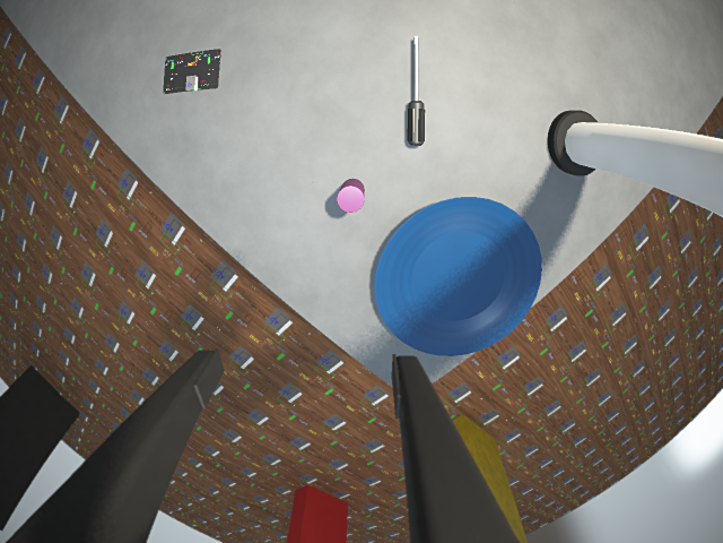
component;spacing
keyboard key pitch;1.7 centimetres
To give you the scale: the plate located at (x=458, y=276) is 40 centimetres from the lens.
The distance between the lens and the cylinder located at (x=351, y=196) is 31 centimetres.
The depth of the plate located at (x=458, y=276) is 40 centimetres.
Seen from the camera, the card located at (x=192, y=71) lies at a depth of 30.2 centimetres.
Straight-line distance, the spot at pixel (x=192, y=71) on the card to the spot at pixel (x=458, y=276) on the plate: 41.2 centimetres.
